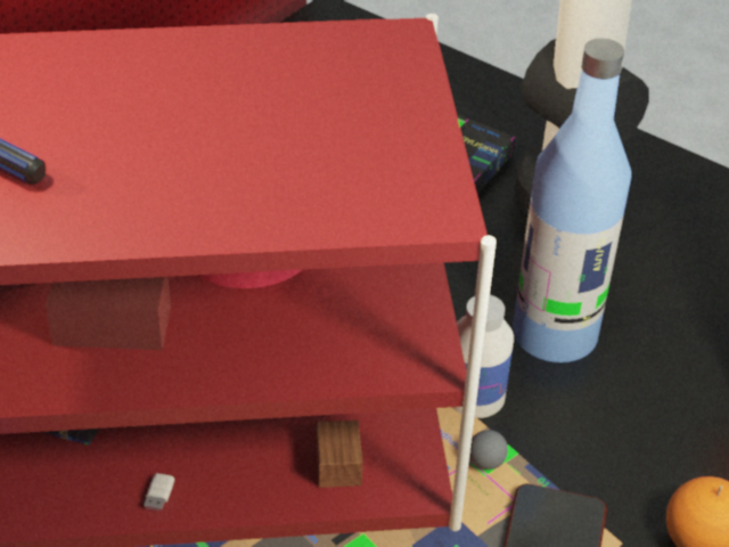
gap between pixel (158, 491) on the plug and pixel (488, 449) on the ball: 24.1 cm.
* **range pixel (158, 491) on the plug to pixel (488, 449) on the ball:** 24.1 cm.
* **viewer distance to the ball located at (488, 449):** 100.5 cm.
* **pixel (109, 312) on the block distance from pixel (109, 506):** 16.7 cm.
